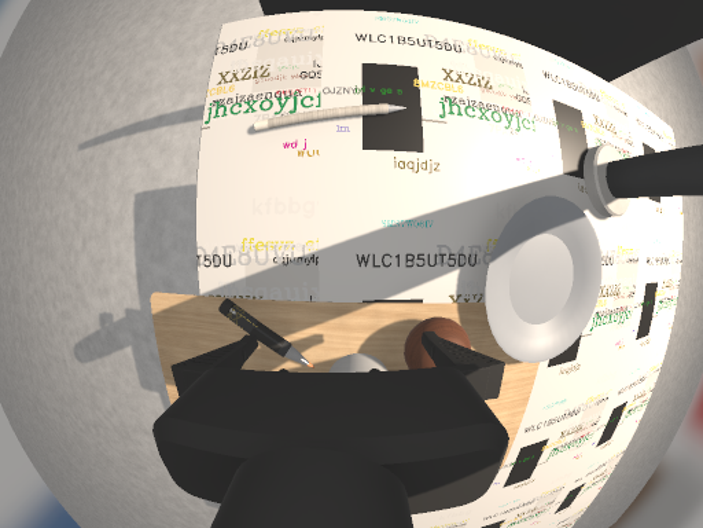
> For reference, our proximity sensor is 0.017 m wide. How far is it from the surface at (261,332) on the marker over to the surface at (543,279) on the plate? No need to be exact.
~0.28 m
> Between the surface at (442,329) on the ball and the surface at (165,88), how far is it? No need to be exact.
~1.25 m
